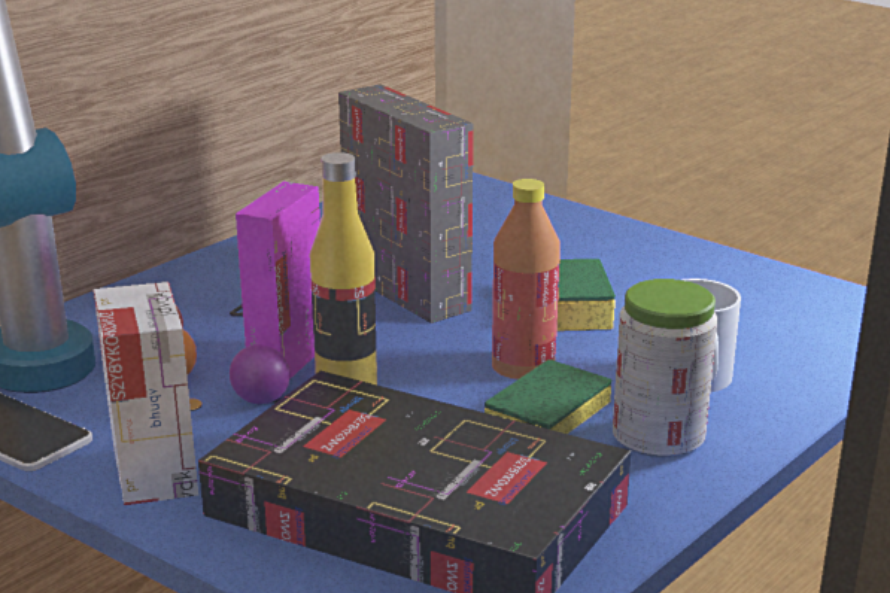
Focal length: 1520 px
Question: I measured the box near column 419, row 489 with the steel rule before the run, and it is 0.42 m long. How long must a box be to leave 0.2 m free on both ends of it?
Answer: 0.82 m

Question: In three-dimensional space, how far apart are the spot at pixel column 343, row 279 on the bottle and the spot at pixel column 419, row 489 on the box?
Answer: around 0.36 m

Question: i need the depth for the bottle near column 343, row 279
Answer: around 1.83 m

